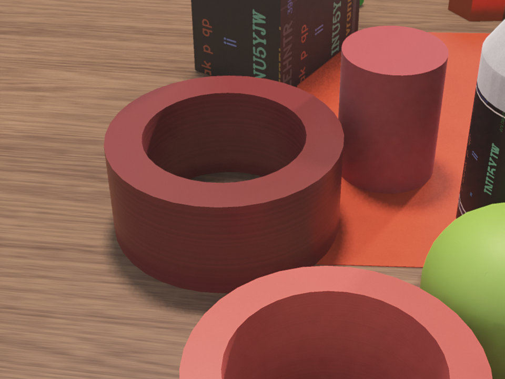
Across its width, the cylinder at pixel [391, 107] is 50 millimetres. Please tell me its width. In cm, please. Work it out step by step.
Real size ≈ 5.0 cm (from the question)
Answer: 5.0 cm
